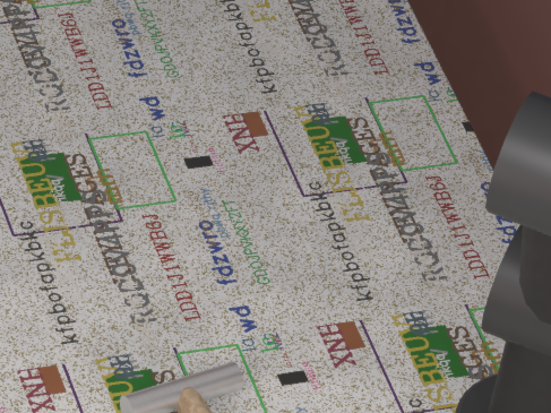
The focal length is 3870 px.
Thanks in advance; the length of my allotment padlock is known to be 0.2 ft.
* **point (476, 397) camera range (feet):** 11.2
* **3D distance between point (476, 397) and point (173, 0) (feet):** 2
